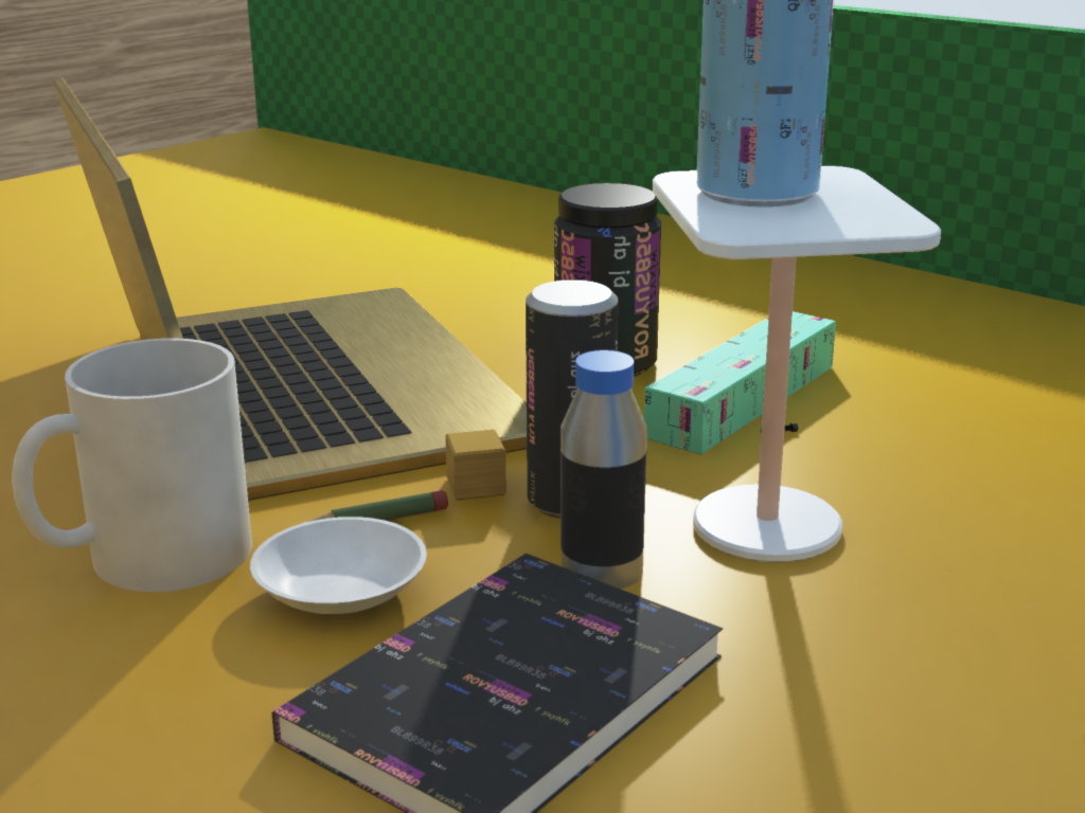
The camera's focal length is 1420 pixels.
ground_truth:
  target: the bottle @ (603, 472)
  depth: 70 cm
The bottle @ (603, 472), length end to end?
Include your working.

Depth ≈ 70.0 cm (as stated)
Opposite edges: (603, 350), (603, 582)
Size in the image = 582 - 350 = 232 px
True size = depth · size in the image / focal length = 70.0 · 232 / 1420 = 11.4 cm
